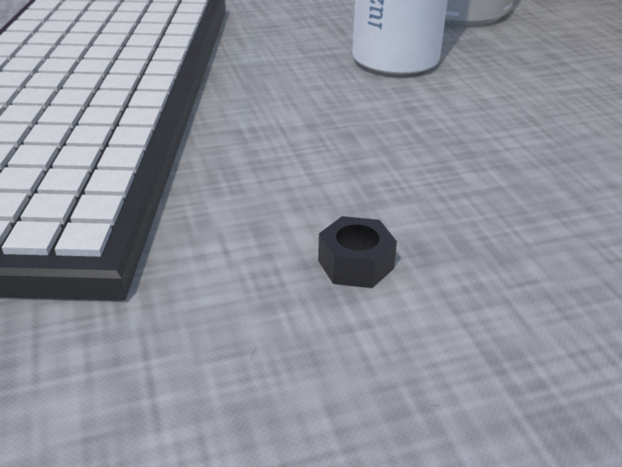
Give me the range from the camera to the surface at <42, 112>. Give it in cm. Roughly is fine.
It's roughly 34 centimeters from the lens.
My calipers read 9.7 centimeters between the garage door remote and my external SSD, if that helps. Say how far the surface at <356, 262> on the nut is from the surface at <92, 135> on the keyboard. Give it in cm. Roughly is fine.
About 14 centimeters.
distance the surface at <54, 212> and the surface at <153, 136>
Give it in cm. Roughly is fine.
approx 7 centimeters
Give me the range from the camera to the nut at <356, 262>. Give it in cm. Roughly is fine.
Estimated at 26 centimeters.
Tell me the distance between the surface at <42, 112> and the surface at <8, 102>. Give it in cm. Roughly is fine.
My estimate is 2 centimeters.
